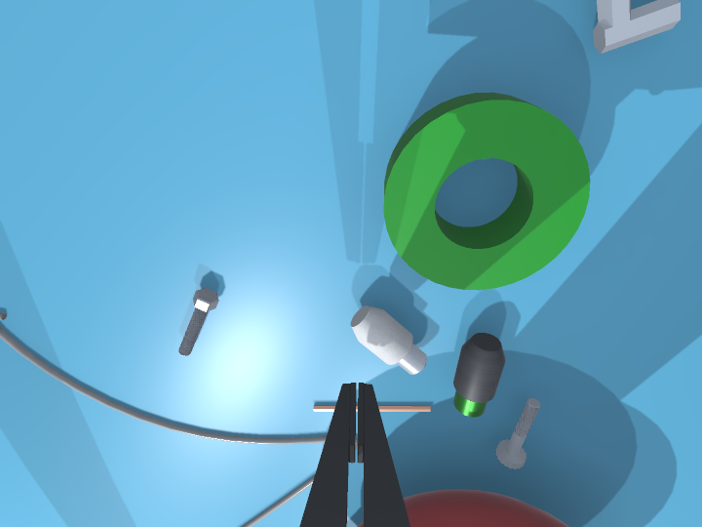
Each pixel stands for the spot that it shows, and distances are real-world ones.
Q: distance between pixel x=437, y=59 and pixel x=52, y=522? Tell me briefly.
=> 390 mm or so.
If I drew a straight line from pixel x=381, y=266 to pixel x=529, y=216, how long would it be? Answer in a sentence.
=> That's roughly 61 mm.
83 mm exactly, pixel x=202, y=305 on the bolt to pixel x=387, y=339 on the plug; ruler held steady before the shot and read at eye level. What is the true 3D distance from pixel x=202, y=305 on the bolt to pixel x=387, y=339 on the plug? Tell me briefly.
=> 83 mm
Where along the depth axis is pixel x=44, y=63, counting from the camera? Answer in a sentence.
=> That's 145 mm.
